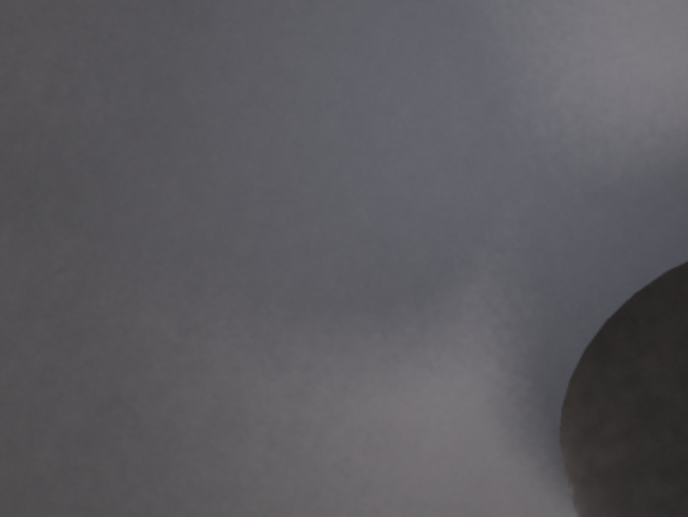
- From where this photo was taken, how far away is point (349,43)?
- 156 mm
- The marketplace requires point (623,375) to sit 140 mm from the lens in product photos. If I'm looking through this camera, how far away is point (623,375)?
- 149 mm
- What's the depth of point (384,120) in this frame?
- 160 mm
